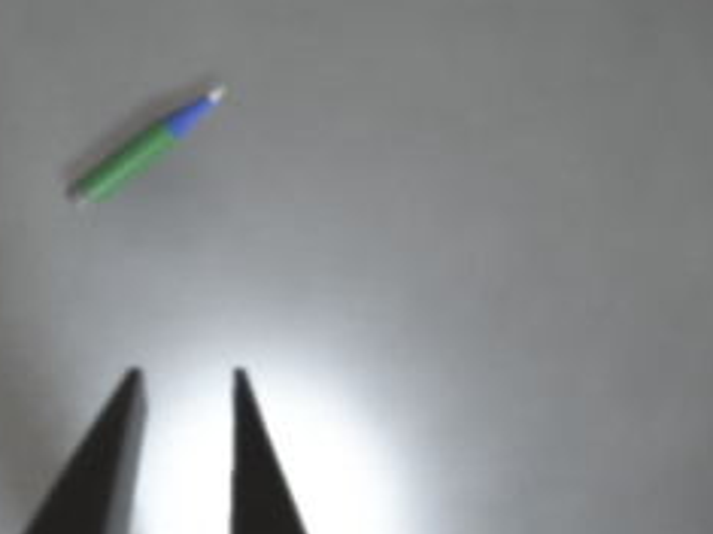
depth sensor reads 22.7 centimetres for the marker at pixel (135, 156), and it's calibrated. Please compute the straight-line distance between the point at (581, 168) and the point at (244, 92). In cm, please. 16.4 cm
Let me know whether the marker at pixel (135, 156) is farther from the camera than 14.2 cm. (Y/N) Y
